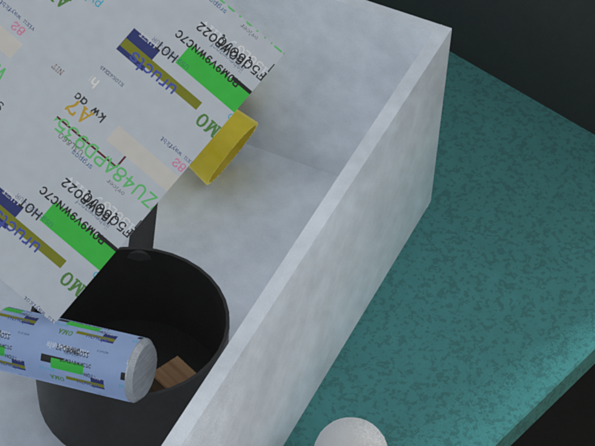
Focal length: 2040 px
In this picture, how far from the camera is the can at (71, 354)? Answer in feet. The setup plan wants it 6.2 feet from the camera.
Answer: 5.4
